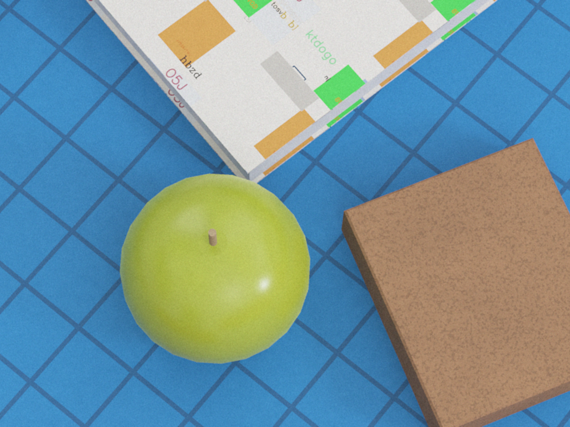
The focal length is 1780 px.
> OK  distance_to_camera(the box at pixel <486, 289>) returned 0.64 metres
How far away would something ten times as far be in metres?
That would be 6.4 metres.
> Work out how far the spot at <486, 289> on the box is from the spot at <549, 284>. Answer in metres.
Straight-line distance, the spot at <486, 289> on the box to the spot at <549, 284>: 0.023 metres.
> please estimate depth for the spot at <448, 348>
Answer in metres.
The depth of the spot at <448, 348> is 0.633 metres.
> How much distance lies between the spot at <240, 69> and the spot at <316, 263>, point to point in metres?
Measured point to point, the spot at <240, 69> and the spot at <316, 263> are 0.079 metres apart.
